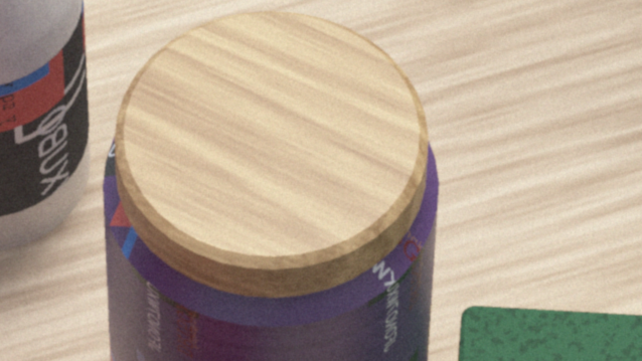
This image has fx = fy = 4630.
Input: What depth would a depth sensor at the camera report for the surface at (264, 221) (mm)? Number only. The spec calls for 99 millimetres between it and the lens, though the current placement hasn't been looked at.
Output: 977
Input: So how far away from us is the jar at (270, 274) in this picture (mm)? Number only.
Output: 974
